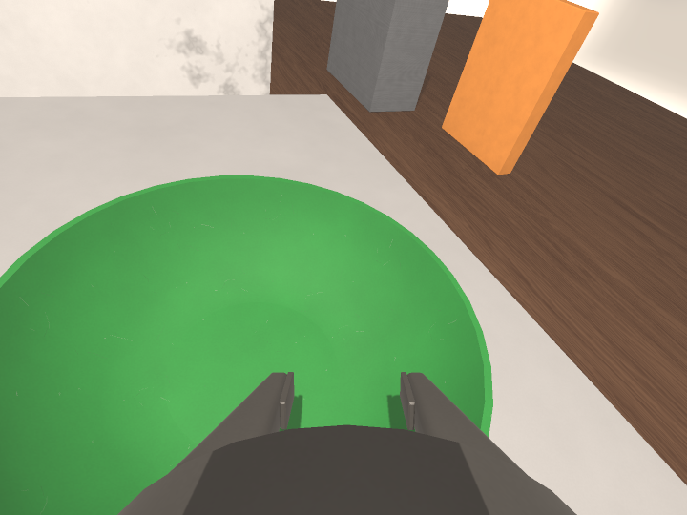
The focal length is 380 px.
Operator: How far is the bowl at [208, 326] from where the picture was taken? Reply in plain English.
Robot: The bowl at [208, 326] sits about 18 centimeters away.
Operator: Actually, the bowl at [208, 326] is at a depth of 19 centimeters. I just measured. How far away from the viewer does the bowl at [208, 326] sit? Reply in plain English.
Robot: The answer is 19 centimeters.
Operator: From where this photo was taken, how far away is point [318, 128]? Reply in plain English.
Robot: The camera is 37 centimeters from point [318, 128].
